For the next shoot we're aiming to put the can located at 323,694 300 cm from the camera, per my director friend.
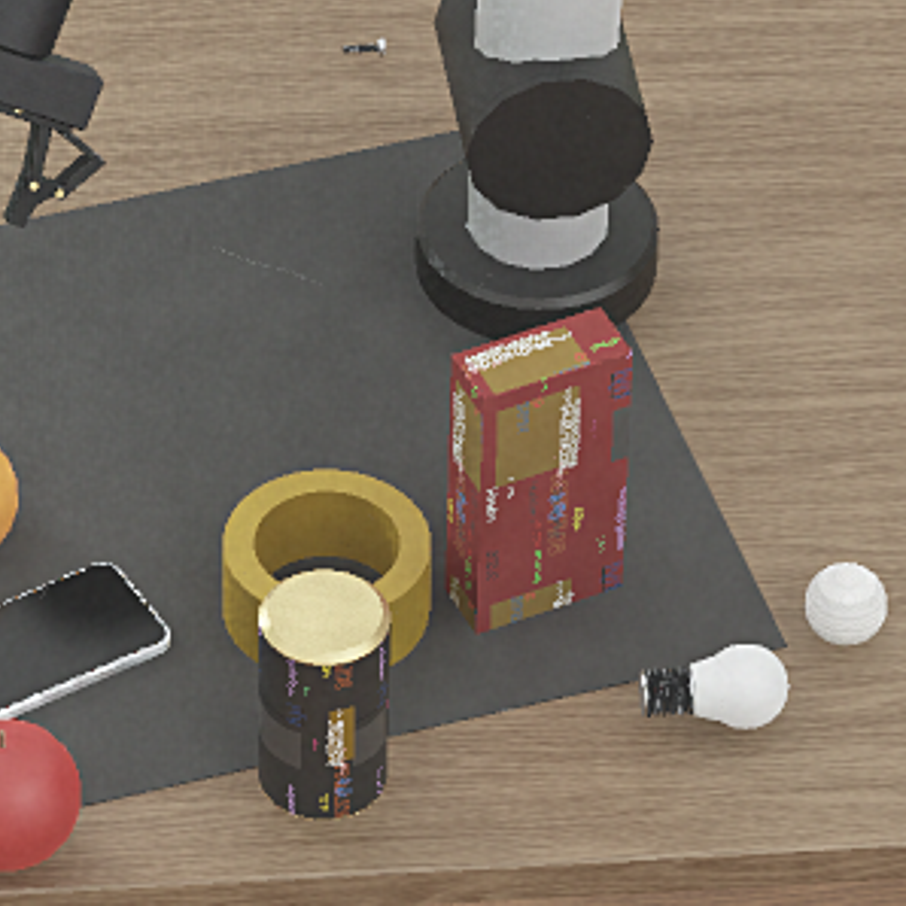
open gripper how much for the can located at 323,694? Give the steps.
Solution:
Depth ≈ 409.2 cm
Edges: (259, 696), (387, 696)
Size in the image = 387 − 259 = 128 px
Focal length ≈ 8140 px
True size = depth × size in the image / focal length = 409.2 × 128 / 8140 = 6.4 cm
